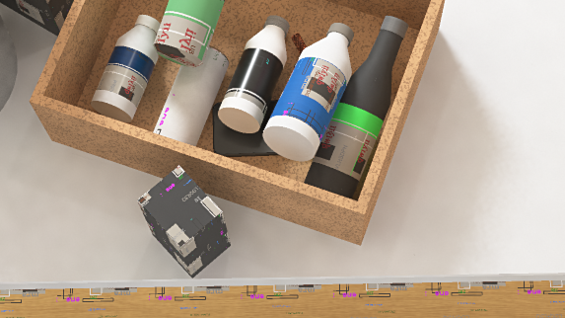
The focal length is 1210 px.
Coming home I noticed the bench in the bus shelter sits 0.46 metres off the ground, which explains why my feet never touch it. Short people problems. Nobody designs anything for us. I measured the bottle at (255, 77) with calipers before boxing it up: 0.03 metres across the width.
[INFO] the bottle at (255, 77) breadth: 0.03 metres
